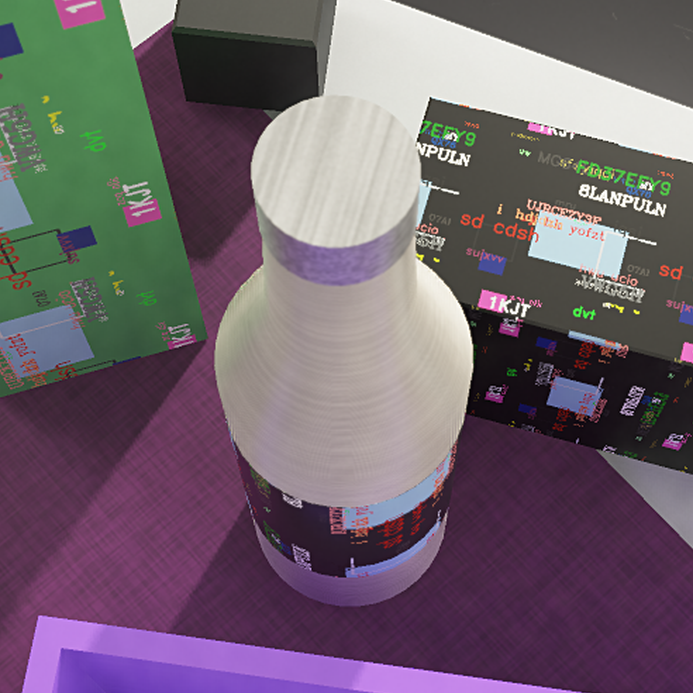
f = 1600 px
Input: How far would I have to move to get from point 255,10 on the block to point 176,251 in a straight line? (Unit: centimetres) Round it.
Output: 10 cm
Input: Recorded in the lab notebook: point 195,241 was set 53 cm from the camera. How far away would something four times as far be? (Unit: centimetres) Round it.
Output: 212 cm
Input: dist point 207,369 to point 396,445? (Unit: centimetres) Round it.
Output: 17 cm
